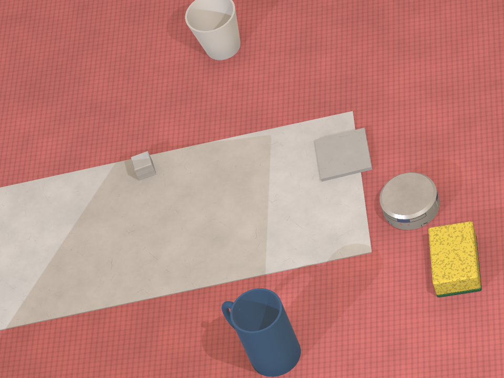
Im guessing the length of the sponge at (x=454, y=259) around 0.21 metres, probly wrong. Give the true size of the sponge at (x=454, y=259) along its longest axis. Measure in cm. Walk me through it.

Depth ≈ 294.1 cm
Edges: (451, 224), (458, 294)
Span in pixels = √((458 − 451)² + (294 − 224)²) = 70 px
Focal length ≈ 2070 px
Real span = depth × span in pixels / focal length = 294.1 × 70 / 2070 = 9.9 cm
